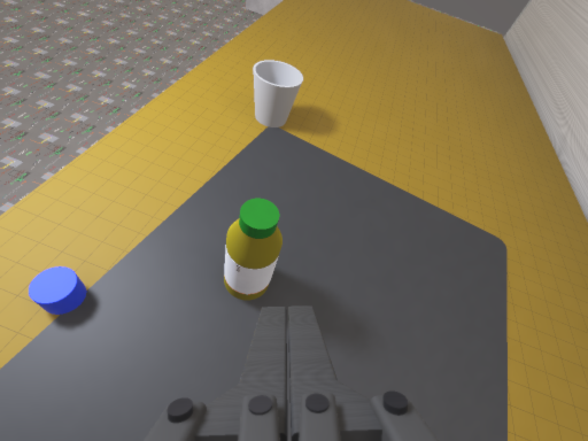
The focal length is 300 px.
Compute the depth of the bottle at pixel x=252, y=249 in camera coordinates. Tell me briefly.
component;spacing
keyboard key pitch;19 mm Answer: The z-distance from the camera to the bottle at pixel x=252, y=249 is 232 mm.
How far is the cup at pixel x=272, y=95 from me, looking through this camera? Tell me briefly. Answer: The range from the camera to the cup at pixel x=272, y=95 is 428 mm.
